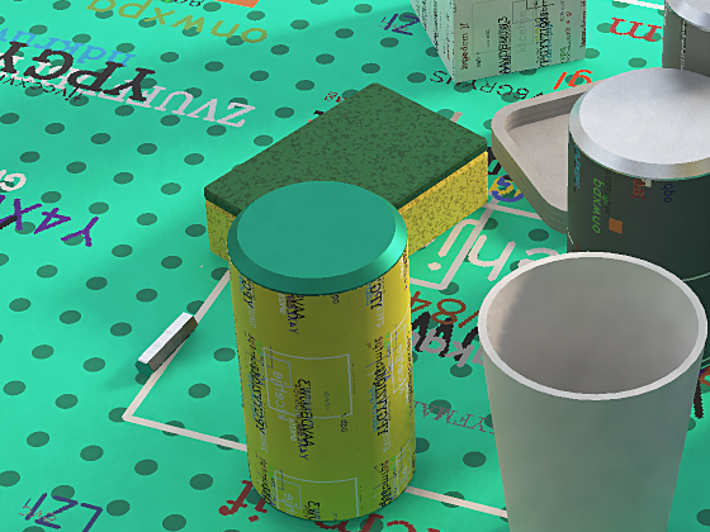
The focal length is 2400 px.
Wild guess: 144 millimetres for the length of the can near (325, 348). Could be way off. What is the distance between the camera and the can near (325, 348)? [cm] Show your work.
Actual size ≈ 13.2 cm
Edges: (315, 181), (328, 520)
Size in the image = sqrt((328 - 315)^2 + (520 - 181)^2) = 339 px
Depth = focal length * actual size / size in the image = 2400 * 13.2 / 339 = 93.5 cm
